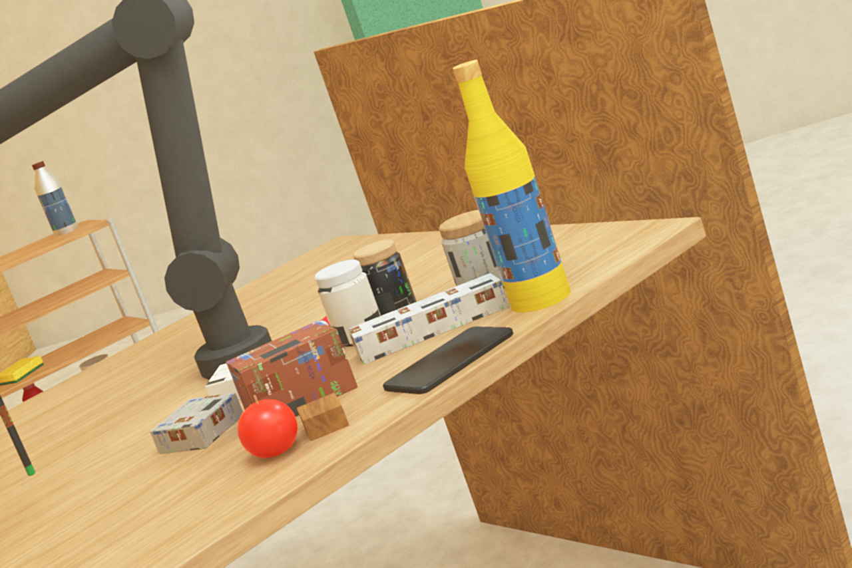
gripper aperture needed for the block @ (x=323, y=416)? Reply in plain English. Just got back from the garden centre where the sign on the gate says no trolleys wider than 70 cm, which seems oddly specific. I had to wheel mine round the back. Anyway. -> The span of the block @ (x=323, y=416) from edge to edge is 5 cm.
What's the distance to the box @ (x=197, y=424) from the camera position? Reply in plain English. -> The distance between the lens and the box @ (x=197, y=424) is 145 cm.
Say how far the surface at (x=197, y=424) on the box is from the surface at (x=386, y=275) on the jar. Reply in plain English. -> Going straight from the surface at (x=197, y=424) on the box to the surface at (x=386, y=275) on the jar covers 35 cm.
